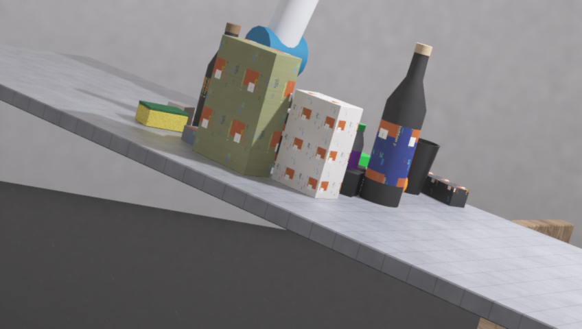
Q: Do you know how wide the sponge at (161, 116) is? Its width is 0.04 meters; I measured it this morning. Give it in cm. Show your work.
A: Real size ≈ 4.0 cm (given)
There's nothing to calculate: the width is 4.0 cm.
